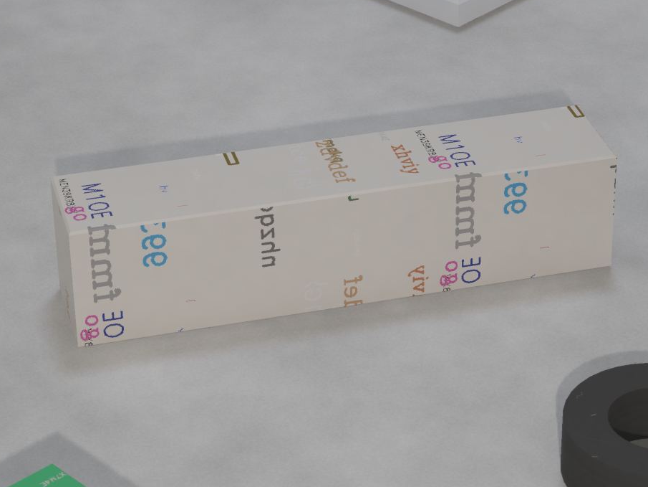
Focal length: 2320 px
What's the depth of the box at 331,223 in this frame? 75.9cm.
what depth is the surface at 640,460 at 67.1cm.
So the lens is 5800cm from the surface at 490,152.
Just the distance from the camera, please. That 5800cm doesn't fit this picture. I'd estimate 77.8cm.
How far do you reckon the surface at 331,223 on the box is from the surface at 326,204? 0.8cm.
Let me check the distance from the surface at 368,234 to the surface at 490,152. 5.1cm.
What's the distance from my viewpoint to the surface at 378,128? 88.6cm.
